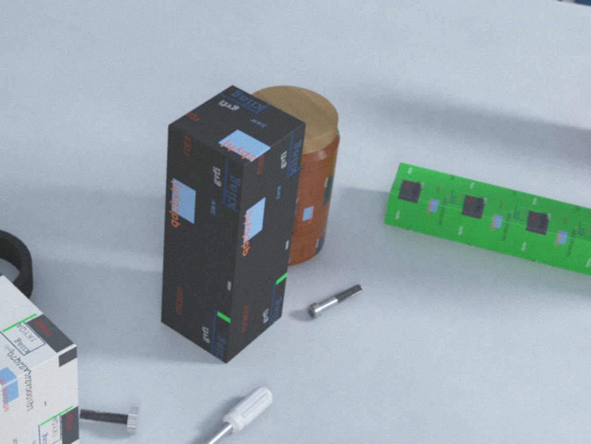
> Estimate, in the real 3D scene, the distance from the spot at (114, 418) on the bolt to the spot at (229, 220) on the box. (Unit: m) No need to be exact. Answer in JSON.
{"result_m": 0.16}
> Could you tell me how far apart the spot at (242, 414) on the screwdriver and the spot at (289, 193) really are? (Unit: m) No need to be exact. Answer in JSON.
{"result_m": 0.16}
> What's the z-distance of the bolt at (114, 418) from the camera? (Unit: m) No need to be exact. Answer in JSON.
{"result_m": 0.86}
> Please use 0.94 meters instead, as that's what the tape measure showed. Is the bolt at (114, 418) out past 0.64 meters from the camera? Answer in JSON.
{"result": true}
